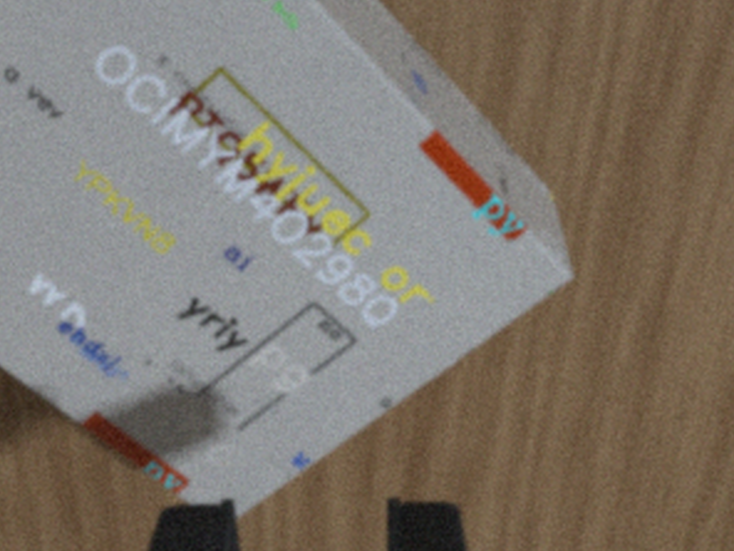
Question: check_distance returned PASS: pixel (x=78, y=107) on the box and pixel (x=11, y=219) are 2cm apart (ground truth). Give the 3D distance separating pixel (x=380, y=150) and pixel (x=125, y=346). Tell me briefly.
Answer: A string stretched from pixel (x=380, y=150) to pixel (x=125, y=346) would measure 4.9cm.

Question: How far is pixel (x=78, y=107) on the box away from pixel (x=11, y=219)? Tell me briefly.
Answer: Taking depth into account, pixel (x=78, y=107) on the box and pixel (x=11, y=219) are 2cm apart.

